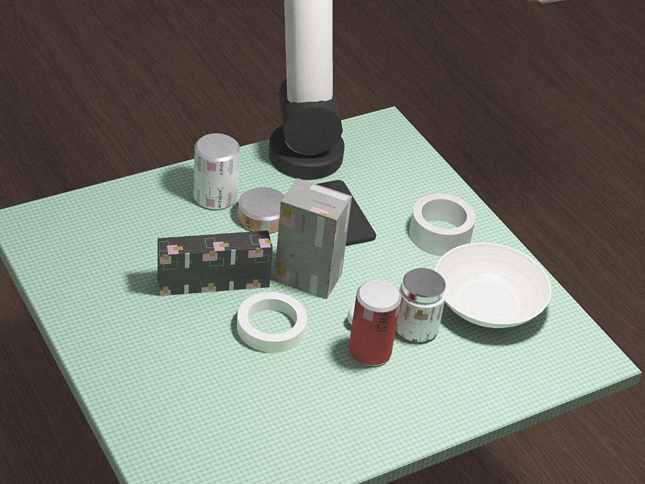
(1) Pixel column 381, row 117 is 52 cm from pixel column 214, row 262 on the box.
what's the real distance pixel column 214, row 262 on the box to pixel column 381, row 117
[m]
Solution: 0.52 metres
